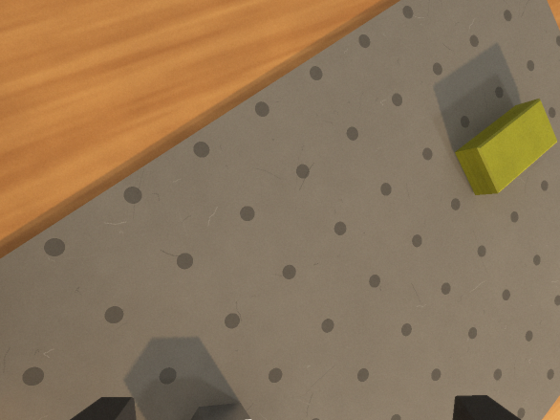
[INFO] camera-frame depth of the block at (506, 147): 8.6 inches
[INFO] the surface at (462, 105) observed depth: 9.1 inches
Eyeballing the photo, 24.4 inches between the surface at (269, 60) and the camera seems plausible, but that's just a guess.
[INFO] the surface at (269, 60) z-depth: 7.6 inches
